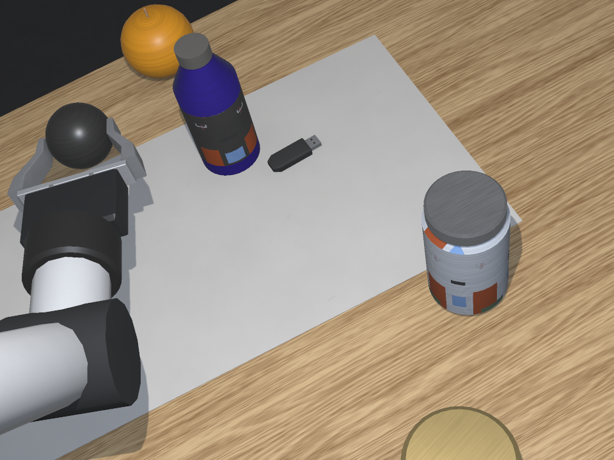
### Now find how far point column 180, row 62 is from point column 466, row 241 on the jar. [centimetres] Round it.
29 cm

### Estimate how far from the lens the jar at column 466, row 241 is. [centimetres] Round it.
64 cm

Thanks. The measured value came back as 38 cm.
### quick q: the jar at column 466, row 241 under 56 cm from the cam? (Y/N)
Y

